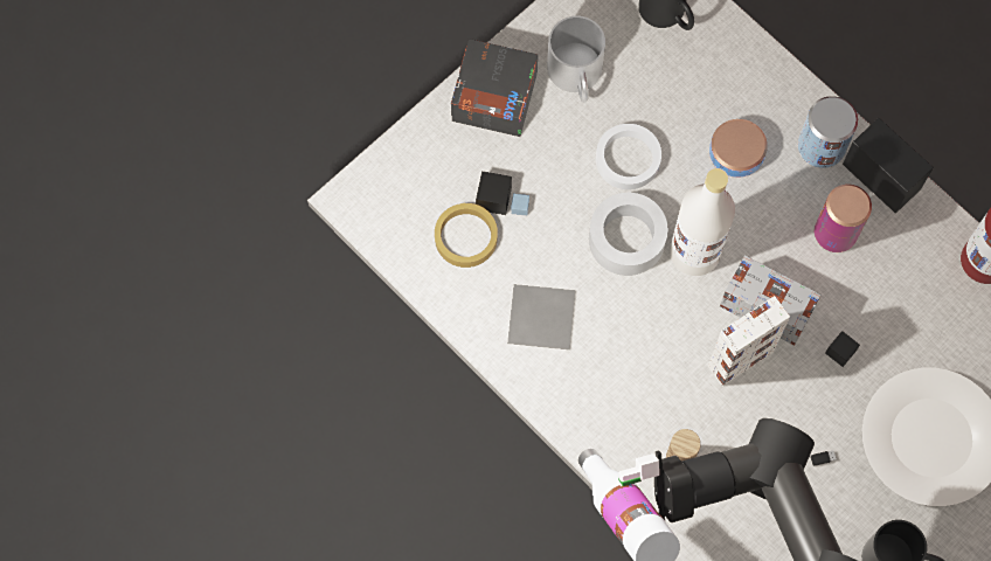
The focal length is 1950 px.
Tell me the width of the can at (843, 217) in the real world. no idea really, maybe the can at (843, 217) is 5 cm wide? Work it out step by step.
Depth ≈ 281.4 cm
Edge pixels: (823, 208), (863, 228)
Span in pixels = √((863 - 823)² + (228 - 208)²) = 45 px
Real span = depth · span in pixels / focal length = 281.4 · 45 / 1950 = 6.5 cm
